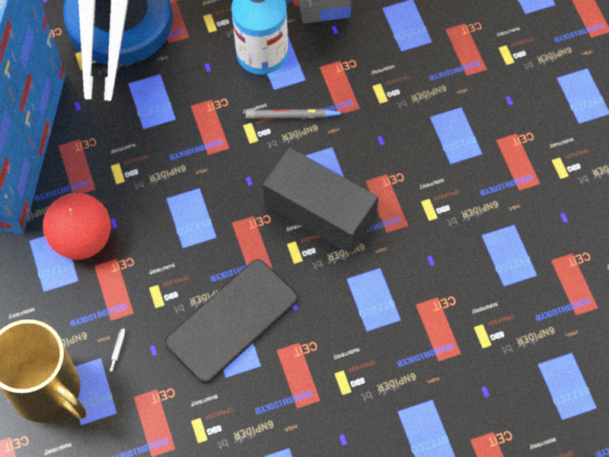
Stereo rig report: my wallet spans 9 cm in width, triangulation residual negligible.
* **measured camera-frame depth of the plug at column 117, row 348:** 154 cm
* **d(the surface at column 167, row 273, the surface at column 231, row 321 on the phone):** 10 cm
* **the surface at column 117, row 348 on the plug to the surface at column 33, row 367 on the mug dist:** 10 cm
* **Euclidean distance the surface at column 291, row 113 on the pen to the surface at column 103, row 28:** 26 cm
